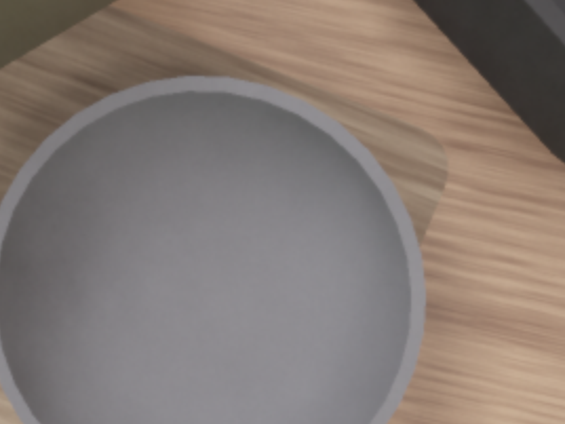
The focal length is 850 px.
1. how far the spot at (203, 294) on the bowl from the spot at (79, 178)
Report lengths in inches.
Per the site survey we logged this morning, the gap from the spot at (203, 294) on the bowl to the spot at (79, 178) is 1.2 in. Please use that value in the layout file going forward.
1.2 in.
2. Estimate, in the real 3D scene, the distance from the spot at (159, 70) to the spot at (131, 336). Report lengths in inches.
1.9 in.
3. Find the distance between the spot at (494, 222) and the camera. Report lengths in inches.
6.3 in.
